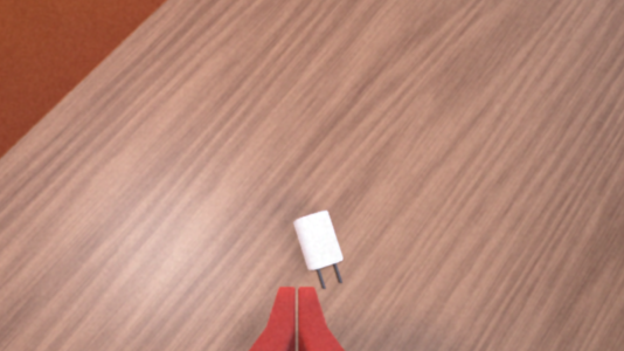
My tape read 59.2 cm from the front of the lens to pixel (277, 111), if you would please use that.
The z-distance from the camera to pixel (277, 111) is 59.2 cm.
